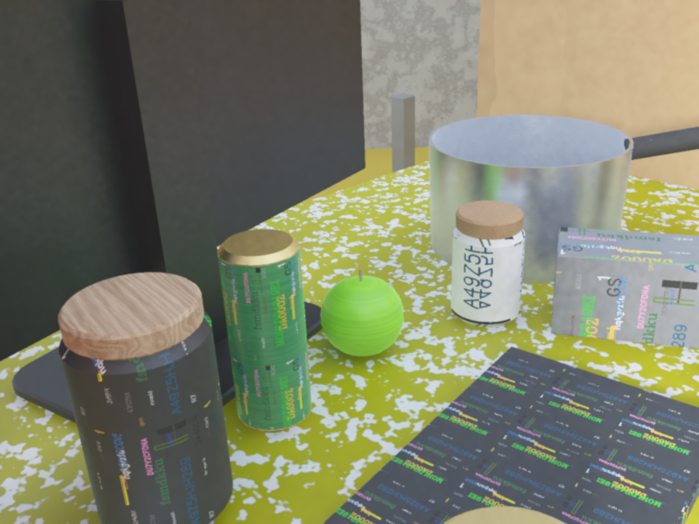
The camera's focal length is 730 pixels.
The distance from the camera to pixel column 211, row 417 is 404 mm.
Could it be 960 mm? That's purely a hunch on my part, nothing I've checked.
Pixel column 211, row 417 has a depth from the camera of 404 mm.
